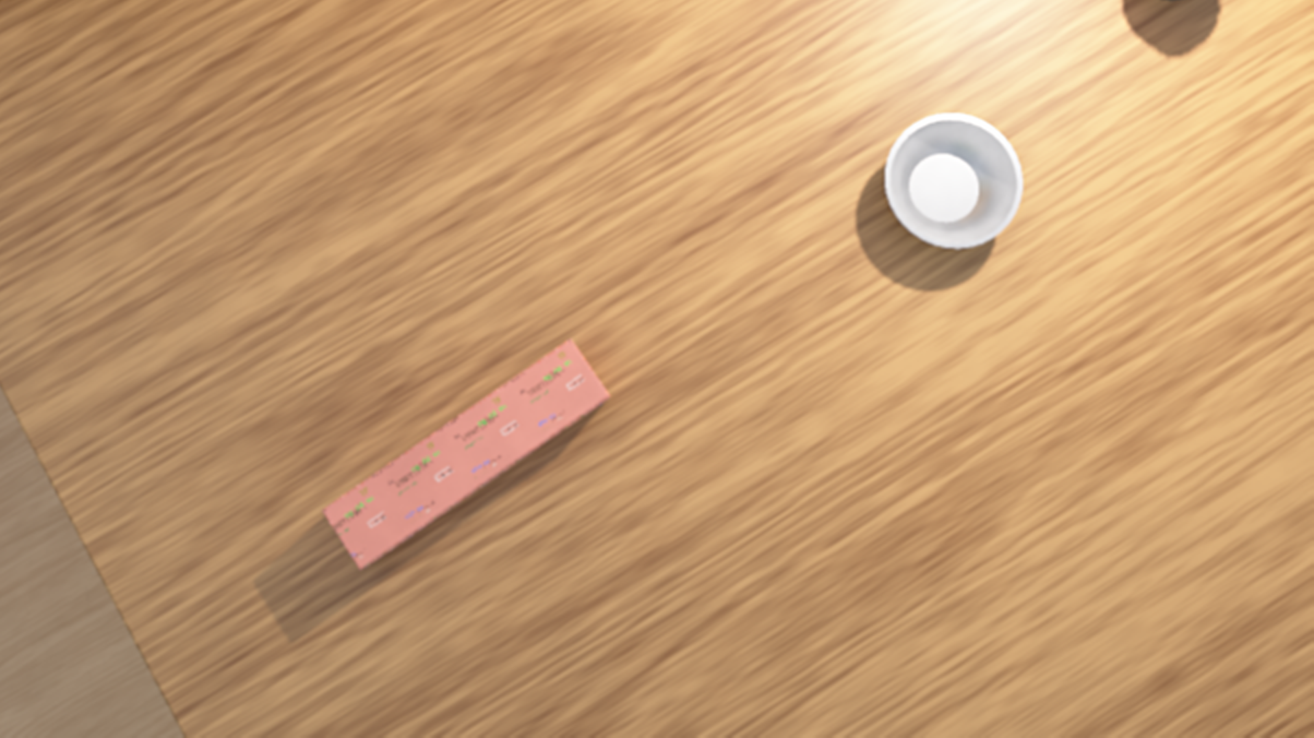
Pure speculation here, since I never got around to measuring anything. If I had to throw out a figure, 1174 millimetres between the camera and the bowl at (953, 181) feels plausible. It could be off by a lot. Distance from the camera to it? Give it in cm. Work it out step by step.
Actual size ≈ 8.7 cm
Edges: (886, 180), (1021, 180)
Size in pixels = 1021 - 886 = 135 px
Focal length ≈ 1490 px
Depth = focal length * actual size / size in pixels = 1490 * 8.7 / 135 = 96.0 cm
